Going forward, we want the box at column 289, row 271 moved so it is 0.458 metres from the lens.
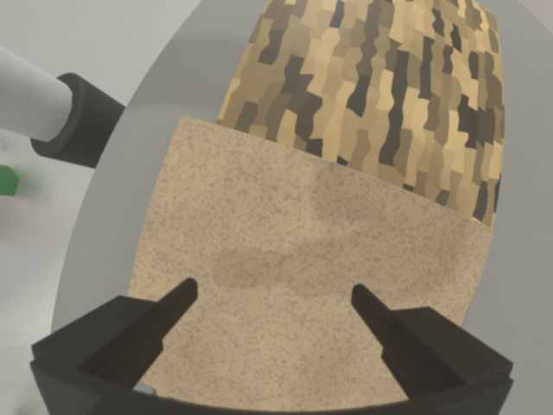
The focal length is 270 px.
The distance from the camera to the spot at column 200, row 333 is 0.169 metres.
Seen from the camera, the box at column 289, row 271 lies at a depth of 0.168 metres.
